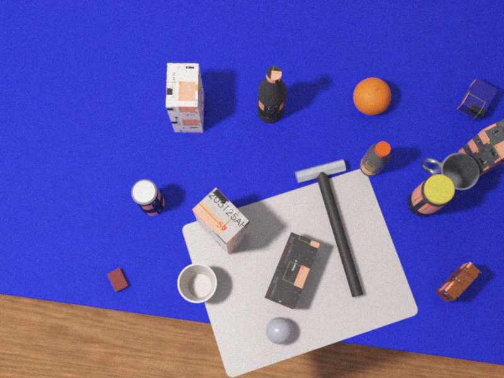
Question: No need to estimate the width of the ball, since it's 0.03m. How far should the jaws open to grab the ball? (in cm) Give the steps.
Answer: Real span ≈ 3.0 cm (your figure)
There's nothing to calculate: the width is 3.0 cm.
